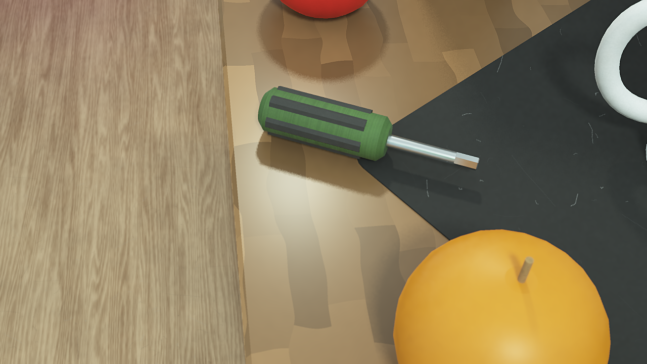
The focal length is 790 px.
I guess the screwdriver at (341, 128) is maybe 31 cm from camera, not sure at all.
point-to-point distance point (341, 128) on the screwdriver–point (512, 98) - 10 cm
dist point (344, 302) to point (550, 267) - 9 cm
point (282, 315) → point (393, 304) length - 4 cm
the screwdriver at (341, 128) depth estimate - 34 cm
